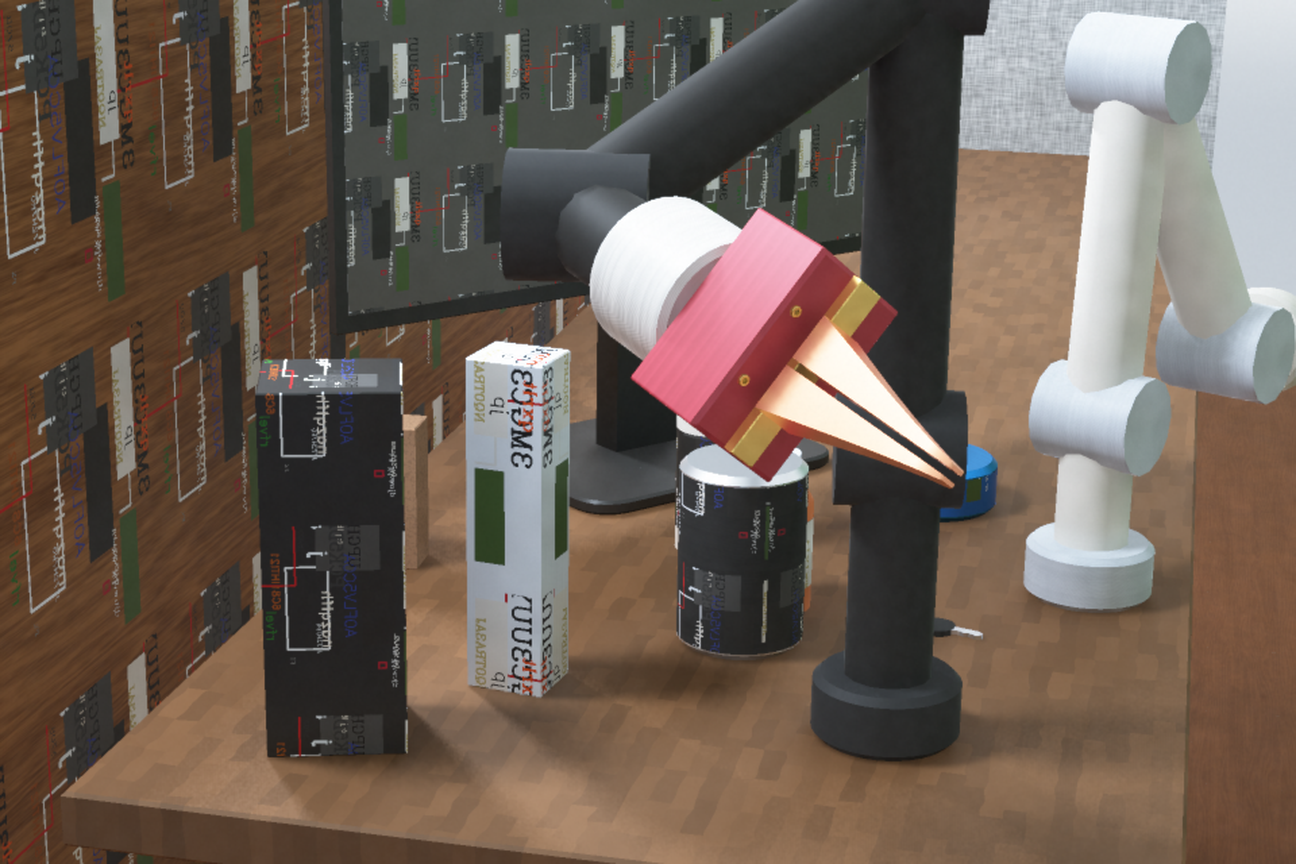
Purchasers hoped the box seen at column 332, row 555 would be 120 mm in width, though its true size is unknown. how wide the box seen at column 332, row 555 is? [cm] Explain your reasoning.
Distance ~ 119.1 cm
Endpoints: (260, 558), (403, 556)
Apparent size = sqrt((403 - 260)**2 + (558 - 556)**2) = 143 px
Focal length ~ 2370 px
True size = distance * apparent size / focal length = 119.1 * 143 / 2370 = 7.2 cm
